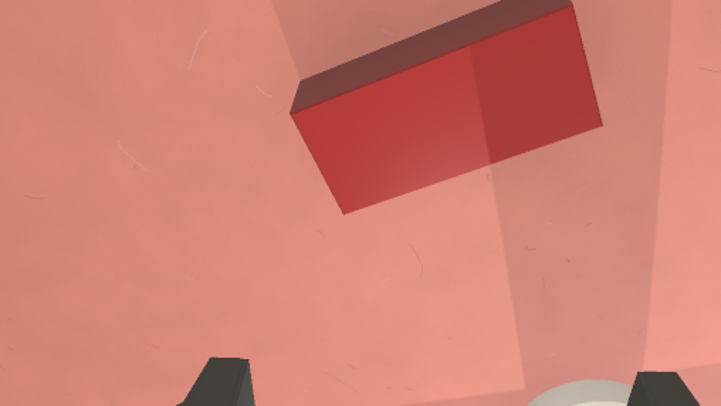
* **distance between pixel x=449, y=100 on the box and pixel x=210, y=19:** 4.3in
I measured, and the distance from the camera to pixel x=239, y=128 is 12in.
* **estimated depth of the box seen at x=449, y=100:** 10in
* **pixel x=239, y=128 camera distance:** 12in
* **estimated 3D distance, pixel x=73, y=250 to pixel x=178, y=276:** 2.2in
